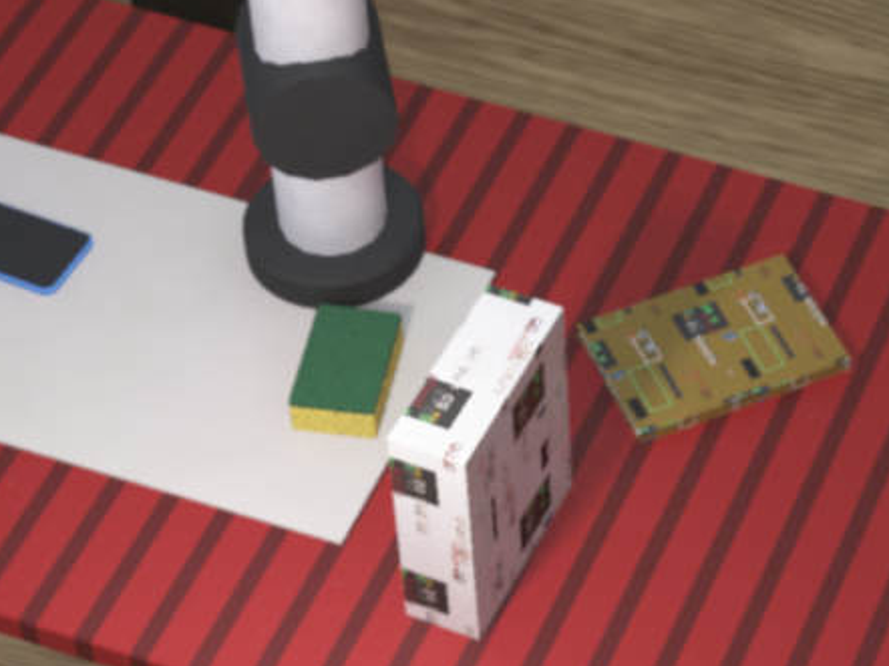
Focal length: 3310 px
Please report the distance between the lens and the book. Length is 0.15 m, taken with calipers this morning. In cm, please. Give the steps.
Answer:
True span = 15.0 cm (your figure)
Endpoints: (608, 384), (817, 310)
Apparent span = √((817 - 608)² + (384 - 310)²) = 222 px
Depth = focal length × true span / apparent span = 3310 × 15.0 / 222 = 223.6 cm
